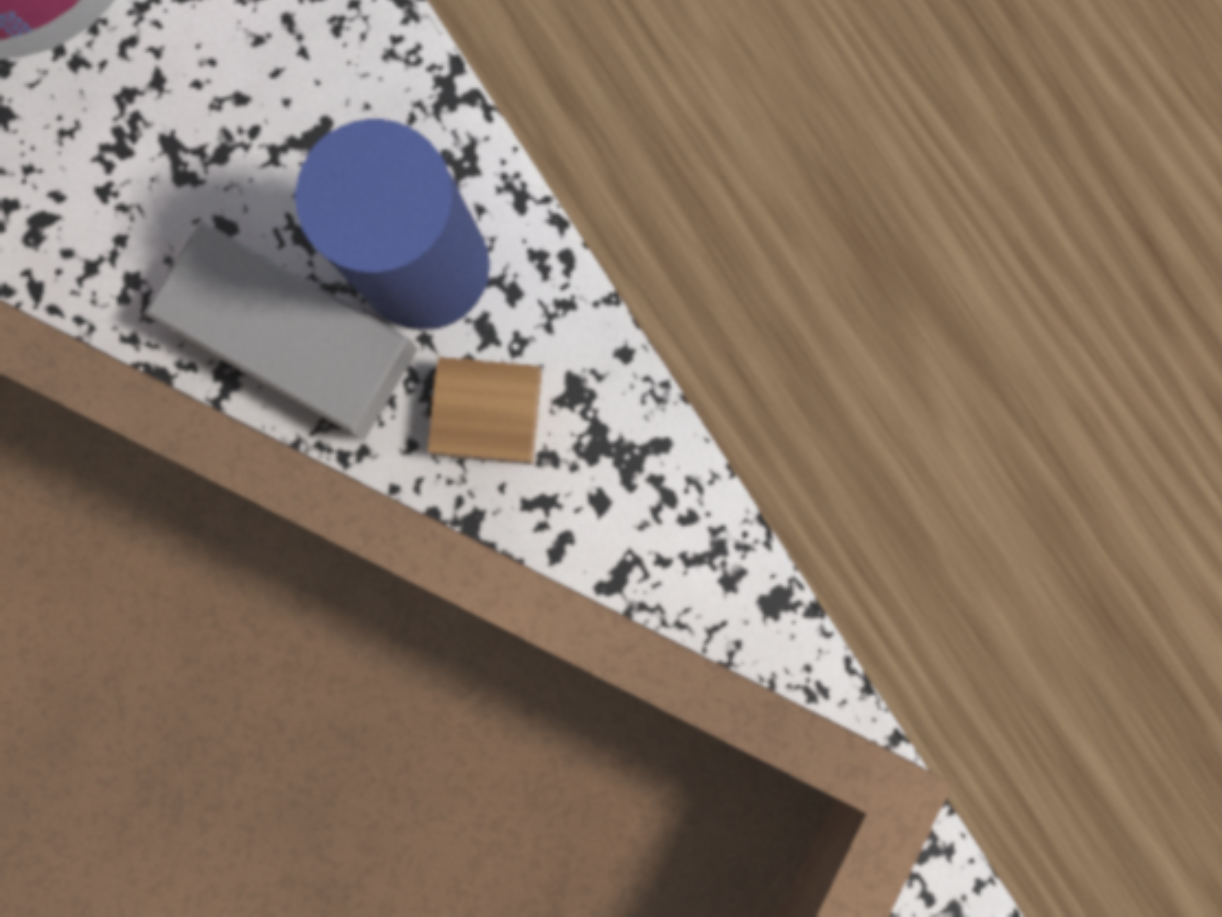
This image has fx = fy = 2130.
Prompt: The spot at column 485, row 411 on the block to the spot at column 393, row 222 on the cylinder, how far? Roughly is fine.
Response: 8 cm

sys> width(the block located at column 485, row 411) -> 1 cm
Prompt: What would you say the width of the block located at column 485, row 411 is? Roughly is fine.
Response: 1 cm

